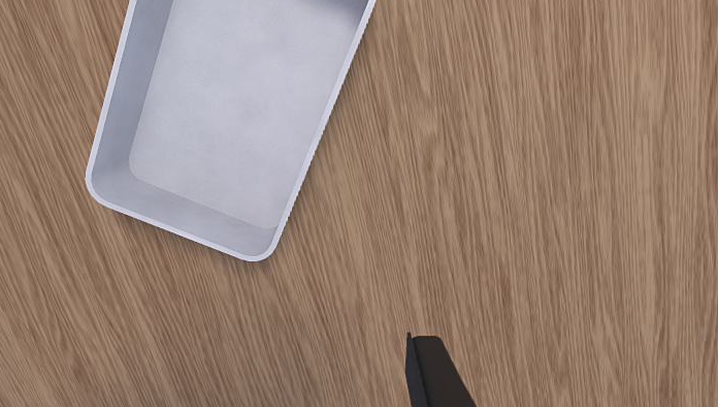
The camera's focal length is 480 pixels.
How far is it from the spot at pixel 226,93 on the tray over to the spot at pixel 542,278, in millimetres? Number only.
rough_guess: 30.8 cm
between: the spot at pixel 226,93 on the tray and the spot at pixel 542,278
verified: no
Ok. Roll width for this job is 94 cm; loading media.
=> 244
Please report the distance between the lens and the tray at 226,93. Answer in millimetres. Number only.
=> 298
